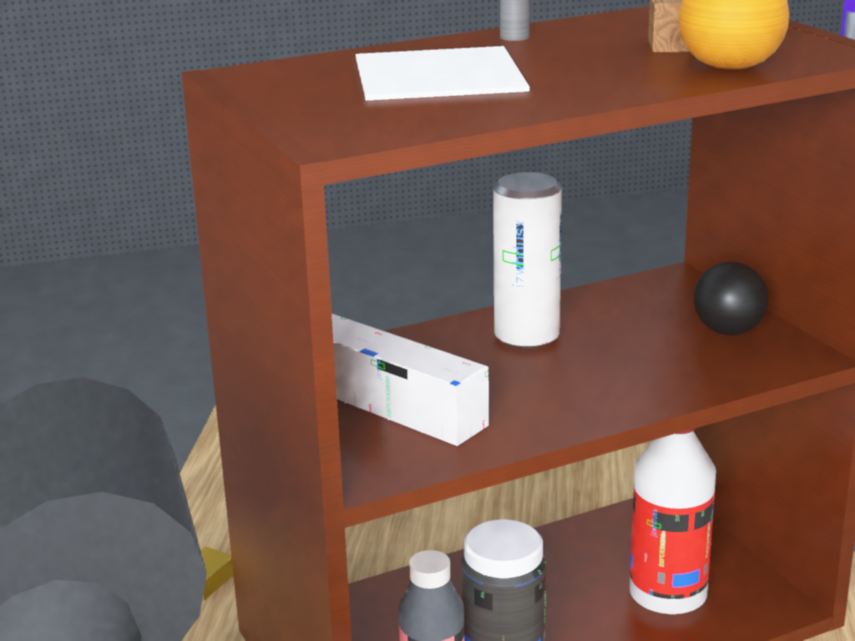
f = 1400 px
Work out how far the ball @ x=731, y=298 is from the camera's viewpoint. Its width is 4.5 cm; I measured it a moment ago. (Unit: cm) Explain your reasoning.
Real size = 4.5 cm (from the question)
Opposite edges: (693, 298), (768, 298)
Size in pixels = 768 - 693 = 75 px
Depth = focal length * real size / size in pixels = 1400 * 4.5 / 75 = 84.0 cm
